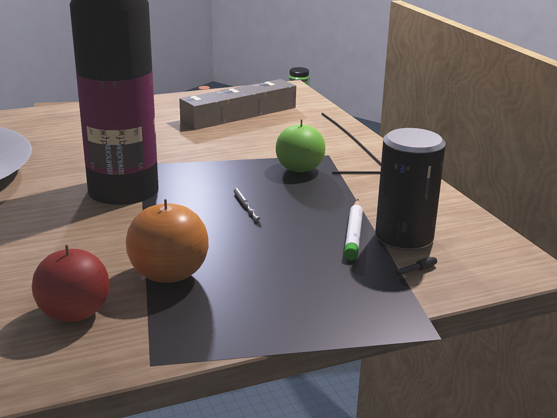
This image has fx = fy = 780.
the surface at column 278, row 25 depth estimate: 4.011 metres
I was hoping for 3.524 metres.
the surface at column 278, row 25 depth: 4.011 metres
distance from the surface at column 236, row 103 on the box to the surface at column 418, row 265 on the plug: 0.5 metres
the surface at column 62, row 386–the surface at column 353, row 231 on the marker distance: 0.363 metres
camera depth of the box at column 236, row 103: 1.208 metres
